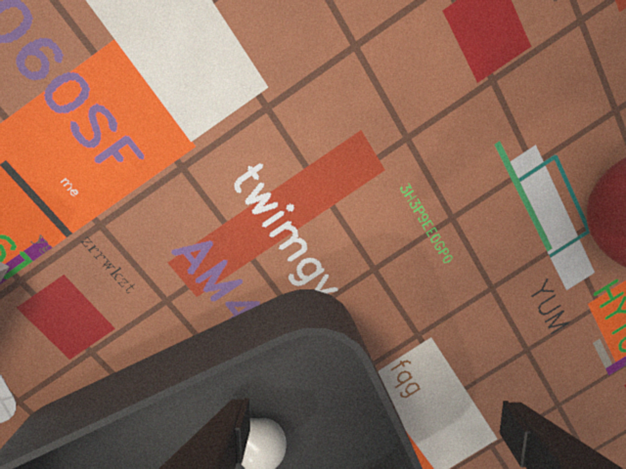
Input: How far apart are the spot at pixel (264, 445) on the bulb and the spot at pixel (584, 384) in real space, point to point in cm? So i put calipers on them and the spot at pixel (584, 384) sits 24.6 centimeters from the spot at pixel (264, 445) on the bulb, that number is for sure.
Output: 24.6 centimeters
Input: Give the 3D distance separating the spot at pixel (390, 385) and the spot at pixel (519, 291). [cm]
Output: approximately 11.3 centimeters
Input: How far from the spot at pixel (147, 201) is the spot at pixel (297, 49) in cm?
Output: approximately 12.4 centimeters
